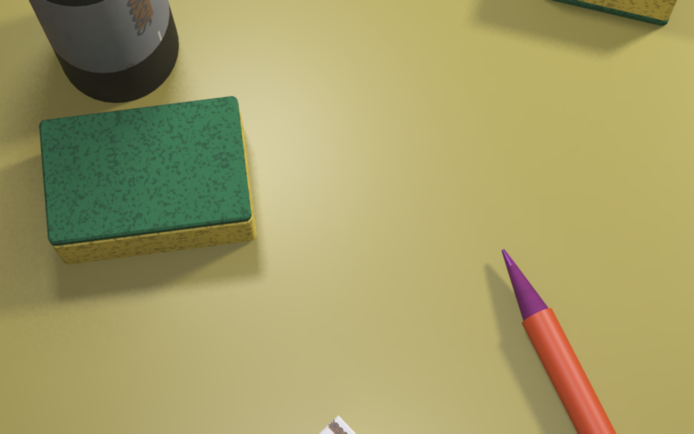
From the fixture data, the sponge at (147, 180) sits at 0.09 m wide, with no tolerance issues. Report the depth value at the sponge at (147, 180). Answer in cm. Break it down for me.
Actual size ≈ 9.0 cm, as given
Edges: (44, 193), (248, 167)
Size in pixels = sqrt((248 - 44)^2 + (193 - 167)^2) = 206 px
Focal length ≈ 1620 px
Distance = focal length * actual size / size in pixels = 1620 * 9.0 / 206 = 70.8 cm
